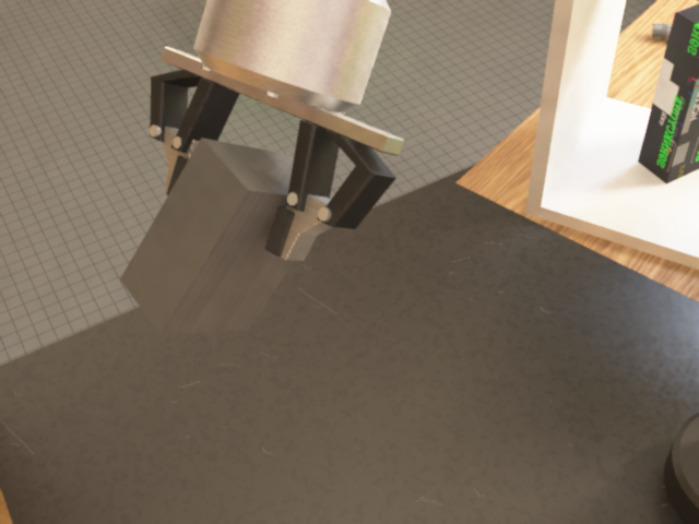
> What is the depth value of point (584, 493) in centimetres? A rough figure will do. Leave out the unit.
64
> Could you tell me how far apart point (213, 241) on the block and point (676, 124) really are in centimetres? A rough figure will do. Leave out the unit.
60
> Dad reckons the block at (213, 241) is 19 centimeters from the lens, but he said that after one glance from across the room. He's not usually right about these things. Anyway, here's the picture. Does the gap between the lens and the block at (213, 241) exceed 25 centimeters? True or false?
True
